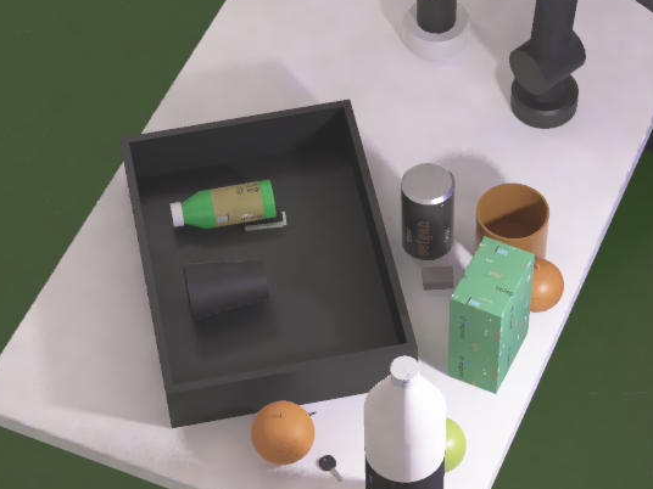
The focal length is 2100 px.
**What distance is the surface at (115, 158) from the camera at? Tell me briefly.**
Approximately 367 centimeters.

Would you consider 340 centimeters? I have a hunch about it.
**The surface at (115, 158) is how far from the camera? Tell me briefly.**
Roughly 367 centimeters from the viewpoint.

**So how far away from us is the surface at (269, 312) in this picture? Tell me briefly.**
About 259 centimeters from the camera.

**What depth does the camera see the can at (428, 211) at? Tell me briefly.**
255 centimeters from the camera.

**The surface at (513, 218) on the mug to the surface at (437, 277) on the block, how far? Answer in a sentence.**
My estimate is 14 centimeters.

